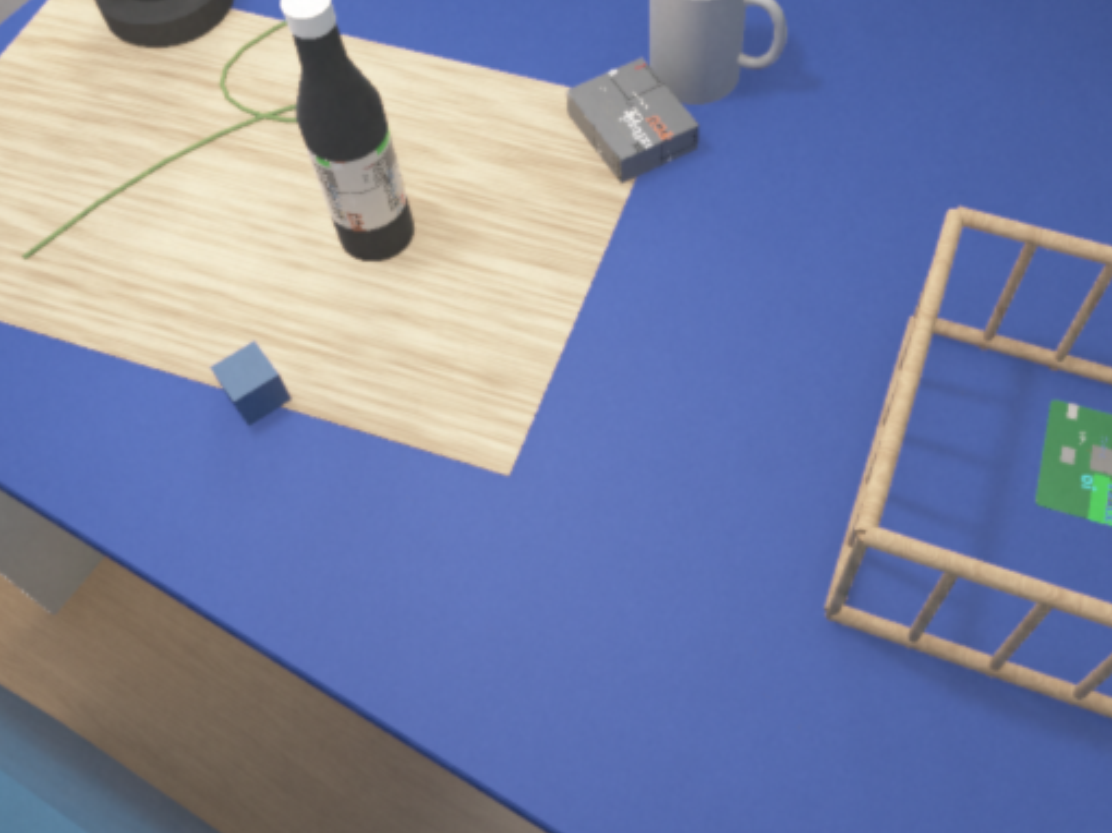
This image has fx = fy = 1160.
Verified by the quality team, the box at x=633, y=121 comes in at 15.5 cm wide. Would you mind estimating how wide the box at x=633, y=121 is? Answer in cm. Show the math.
Real size = 15.5 cm, as given
No estimate is needed, so the answer is 15.5 cm.
